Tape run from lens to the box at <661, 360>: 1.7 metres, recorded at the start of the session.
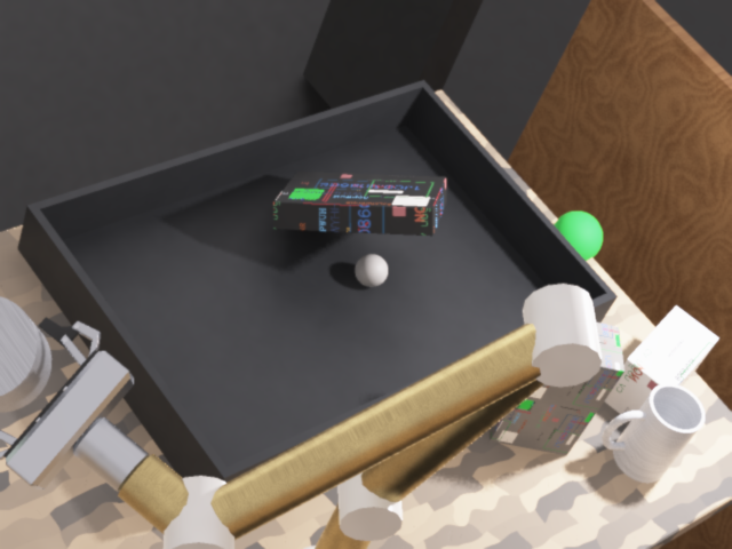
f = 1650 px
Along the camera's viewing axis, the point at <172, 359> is 1.6 metres out.
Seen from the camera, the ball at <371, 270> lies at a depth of 1.71 metres.
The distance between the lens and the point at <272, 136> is 1.76 metres.
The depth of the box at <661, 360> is 1.7 metres.
